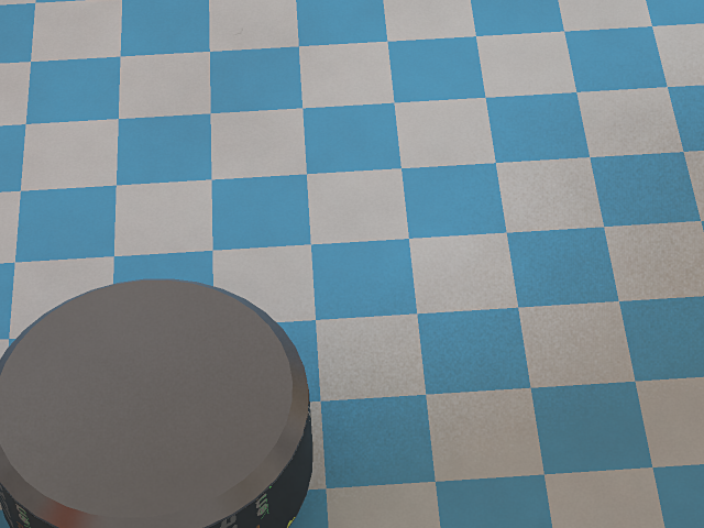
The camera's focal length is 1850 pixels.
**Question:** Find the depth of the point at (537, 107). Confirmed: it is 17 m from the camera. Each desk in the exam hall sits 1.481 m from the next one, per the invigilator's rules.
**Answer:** I think there's been a mix-up: it looks like 0.594 m, not 17 m.

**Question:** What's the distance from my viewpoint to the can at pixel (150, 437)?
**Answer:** About 0.468 m

